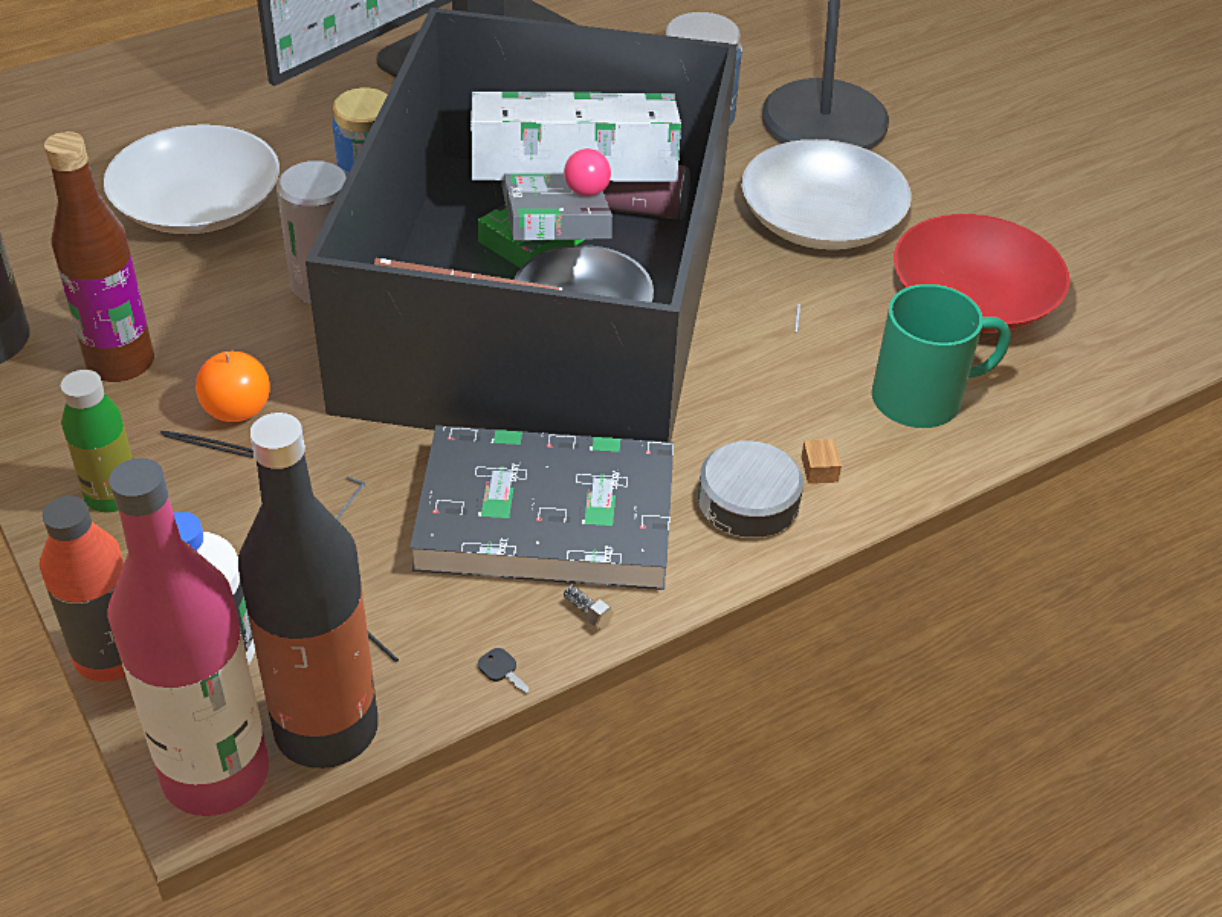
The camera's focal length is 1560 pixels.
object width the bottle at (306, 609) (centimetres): 7.2
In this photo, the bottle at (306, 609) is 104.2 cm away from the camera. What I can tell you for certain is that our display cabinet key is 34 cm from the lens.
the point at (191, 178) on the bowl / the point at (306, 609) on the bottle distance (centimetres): 79.3
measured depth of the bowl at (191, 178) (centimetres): 168
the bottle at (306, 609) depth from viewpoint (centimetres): 104.2
